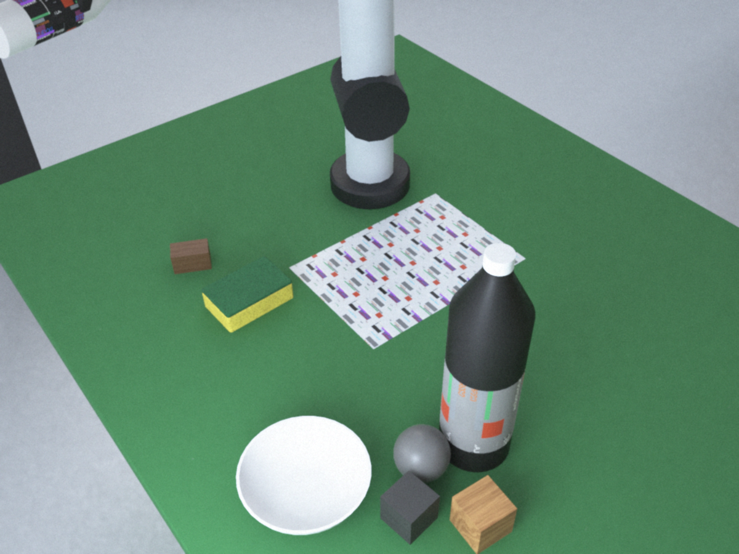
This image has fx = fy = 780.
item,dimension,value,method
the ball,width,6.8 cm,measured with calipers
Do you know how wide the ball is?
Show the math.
Actual span ≈ 6.8 cm (your figure)
Answer: 6.8 cm
